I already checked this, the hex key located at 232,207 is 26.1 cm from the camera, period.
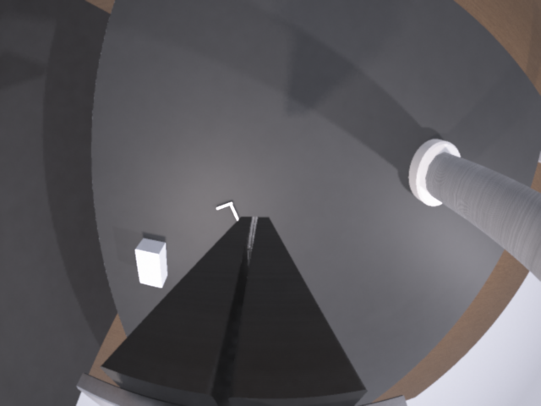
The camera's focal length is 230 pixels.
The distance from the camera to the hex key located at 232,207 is 26.1 cm.
